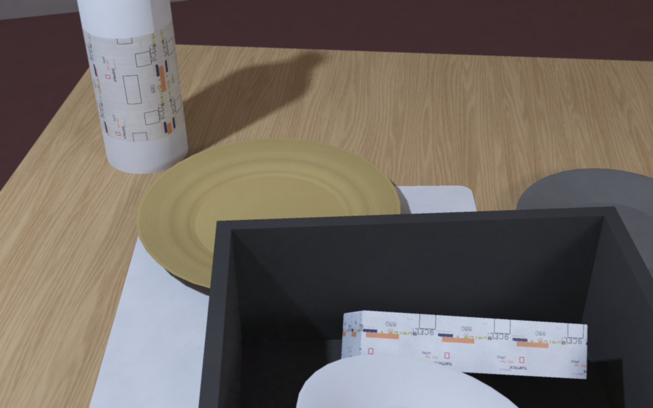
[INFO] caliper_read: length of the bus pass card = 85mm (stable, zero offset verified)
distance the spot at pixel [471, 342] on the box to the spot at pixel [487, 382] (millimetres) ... 103
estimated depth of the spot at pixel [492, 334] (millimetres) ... 589
